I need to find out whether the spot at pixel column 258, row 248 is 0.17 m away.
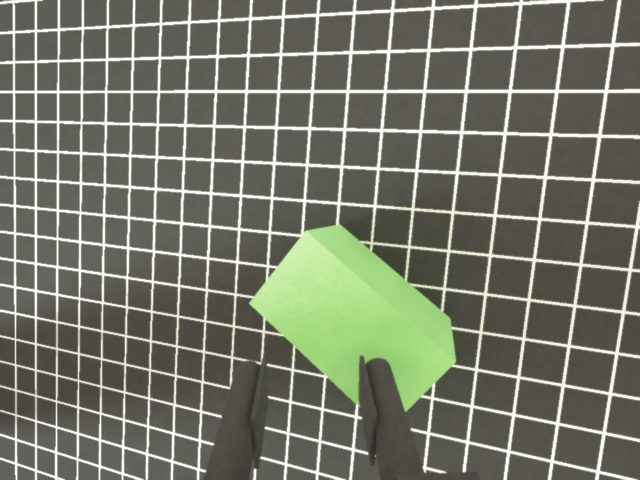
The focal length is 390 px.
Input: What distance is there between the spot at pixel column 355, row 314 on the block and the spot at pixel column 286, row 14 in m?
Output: about 0.162 m
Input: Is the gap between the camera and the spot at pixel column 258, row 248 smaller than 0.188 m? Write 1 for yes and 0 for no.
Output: 0
